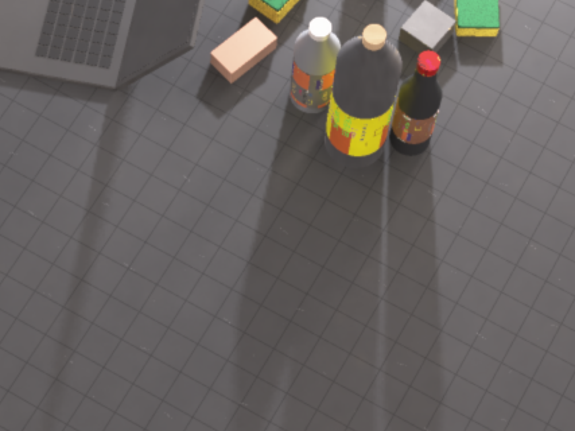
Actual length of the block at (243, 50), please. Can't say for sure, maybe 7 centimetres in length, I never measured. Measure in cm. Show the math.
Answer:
Distance ≈ 255.9 cm
Edges: (218, 70), (268, 29)
Size in pixels = √((268 - 218)² + (70 - 29)²) = 65 px
Focal length ≈ 1740 px
True size = distance · size in pixels / focal length = 255.9 · 65 / 1740 = 9.6 cm
